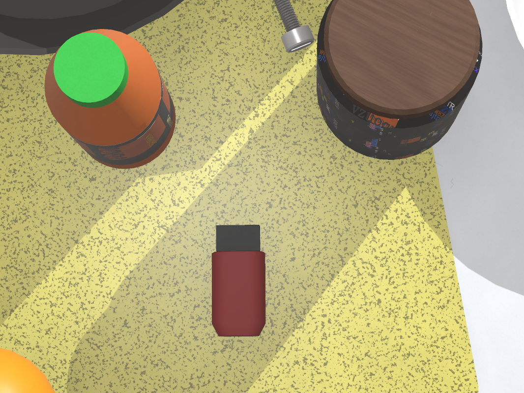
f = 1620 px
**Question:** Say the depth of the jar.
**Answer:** Around 68.8cm.

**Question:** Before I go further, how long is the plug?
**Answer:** It's 5.4cm long.

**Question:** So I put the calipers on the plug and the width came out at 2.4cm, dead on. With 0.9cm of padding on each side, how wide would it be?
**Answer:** It works out to 4.2cm.

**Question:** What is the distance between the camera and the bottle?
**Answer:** 63.9cm.

